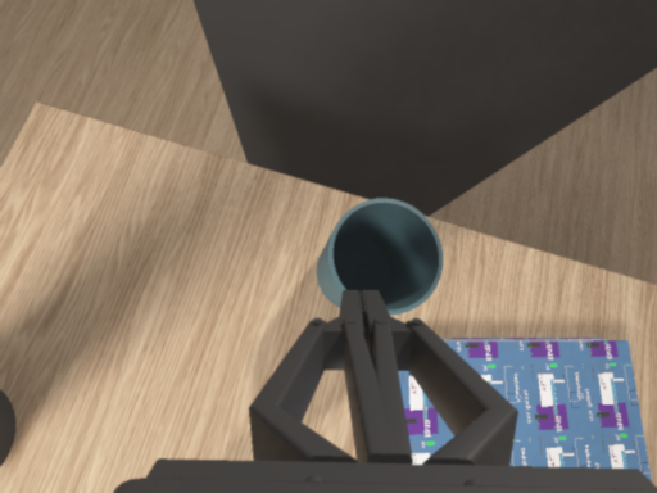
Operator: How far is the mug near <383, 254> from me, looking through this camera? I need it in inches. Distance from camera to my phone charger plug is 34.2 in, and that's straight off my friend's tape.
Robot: 12.2
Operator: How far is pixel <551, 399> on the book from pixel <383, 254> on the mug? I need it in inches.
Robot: 7.9
